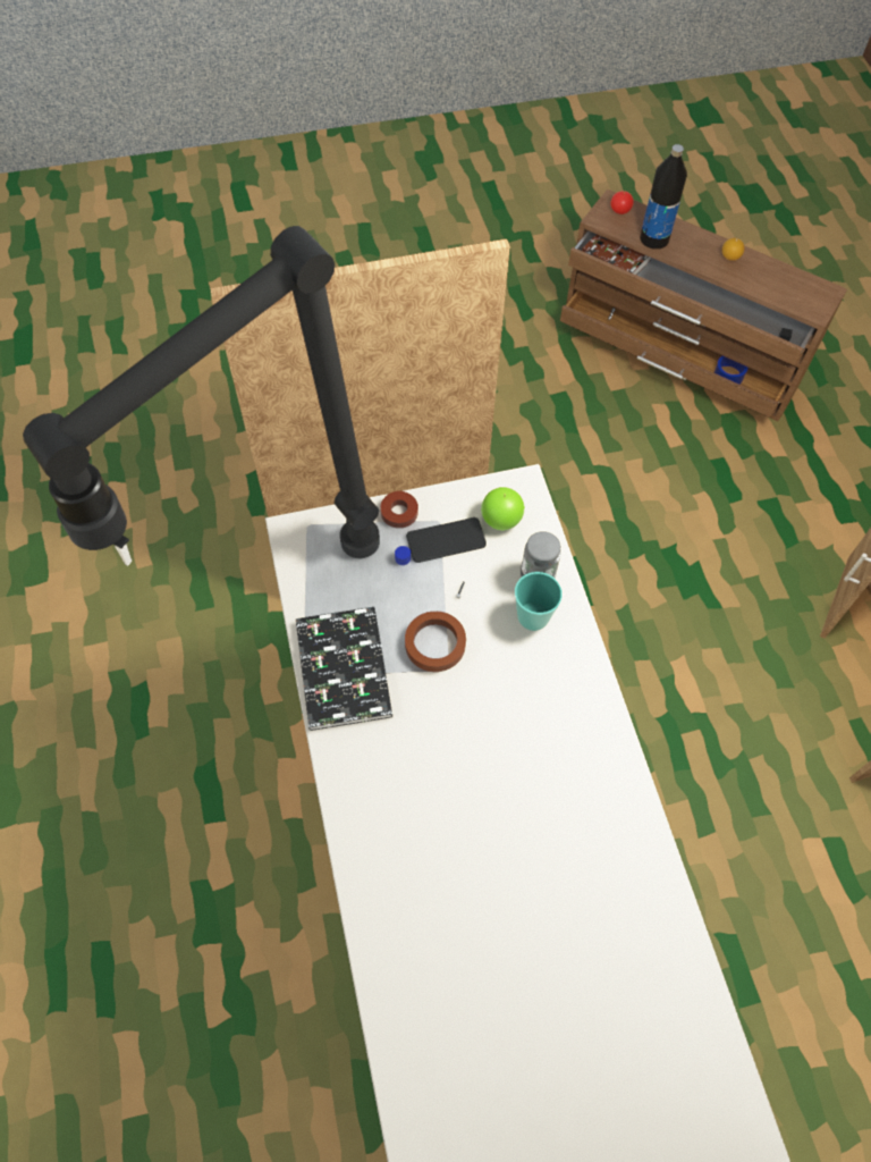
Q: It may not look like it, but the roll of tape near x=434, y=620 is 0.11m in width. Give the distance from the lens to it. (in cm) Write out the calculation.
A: True size ≈ 11.0 cm (given)
Edge pixels: (405, 641), (465, 641)
Apparent size = 465 − 405 = 60 px
Focal length ≈ 990 px
Depth = focal length × true size / apparent size = 990 × 11.0 / 60 = 181.5 cm
